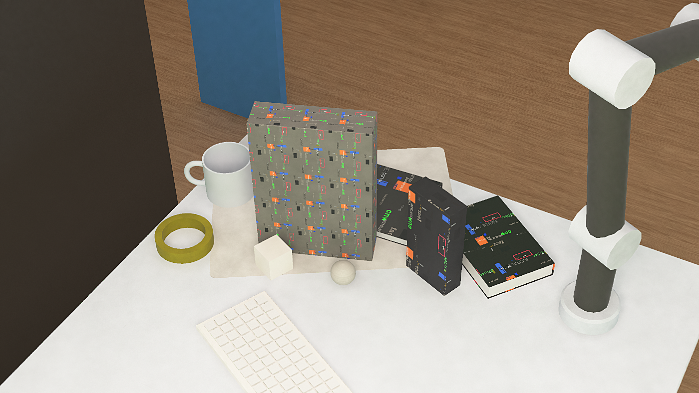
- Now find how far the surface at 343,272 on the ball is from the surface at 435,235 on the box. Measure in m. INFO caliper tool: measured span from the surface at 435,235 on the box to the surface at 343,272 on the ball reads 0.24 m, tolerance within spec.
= 0.24
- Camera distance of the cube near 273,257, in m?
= 2.47
